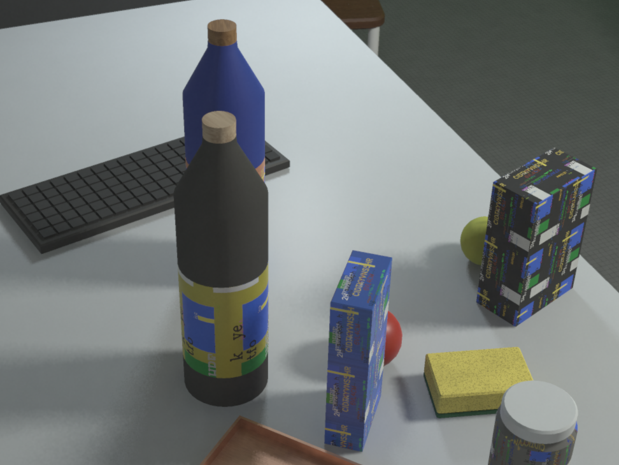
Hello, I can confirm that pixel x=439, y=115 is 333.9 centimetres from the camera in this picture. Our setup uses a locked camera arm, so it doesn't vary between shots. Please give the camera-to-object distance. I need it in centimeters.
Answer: 333.9
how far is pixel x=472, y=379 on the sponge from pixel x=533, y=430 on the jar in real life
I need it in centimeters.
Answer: 21.2
